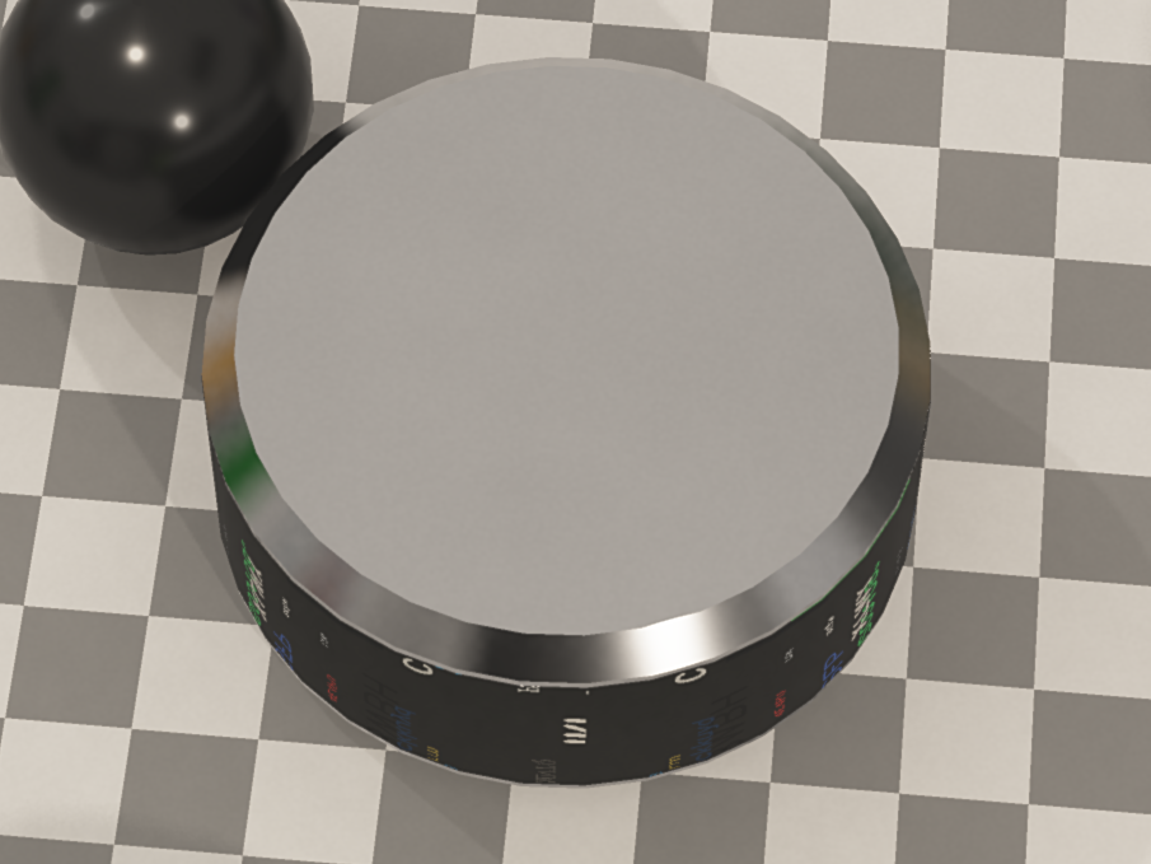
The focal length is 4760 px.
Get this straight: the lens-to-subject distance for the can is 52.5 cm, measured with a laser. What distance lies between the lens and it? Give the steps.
Depth: about 52.5 cm (your figure)
Answer: 52.5 cm
